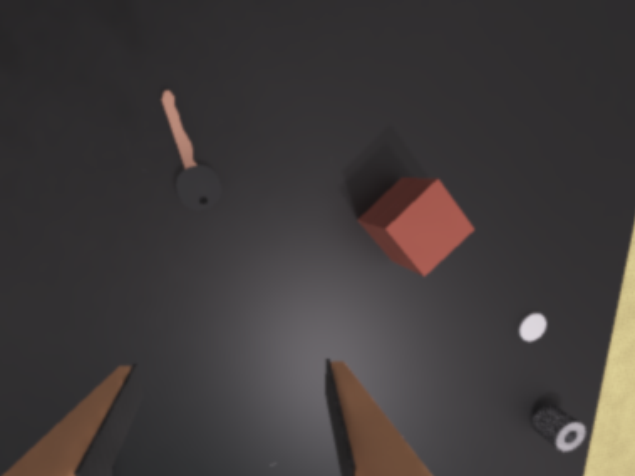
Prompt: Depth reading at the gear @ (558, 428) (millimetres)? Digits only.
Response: 255

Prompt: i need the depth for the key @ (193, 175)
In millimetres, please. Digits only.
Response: 173

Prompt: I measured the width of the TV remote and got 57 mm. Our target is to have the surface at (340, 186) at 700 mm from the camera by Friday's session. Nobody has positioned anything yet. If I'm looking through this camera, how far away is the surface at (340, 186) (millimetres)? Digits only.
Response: 200

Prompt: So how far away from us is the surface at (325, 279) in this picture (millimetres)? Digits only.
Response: 206

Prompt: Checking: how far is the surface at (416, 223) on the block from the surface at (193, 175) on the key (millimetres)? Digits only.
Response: 107

